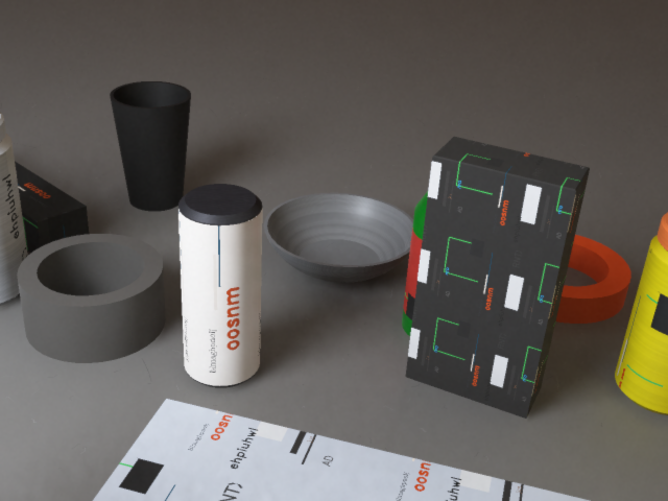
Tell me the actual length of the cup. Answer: roughly 12.1 cm
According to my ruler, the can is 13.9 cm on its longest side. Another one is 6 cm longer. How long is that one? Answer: 19.9 cm
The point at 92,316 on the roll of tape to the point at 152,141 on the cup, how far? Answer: roughly 22.9 cm
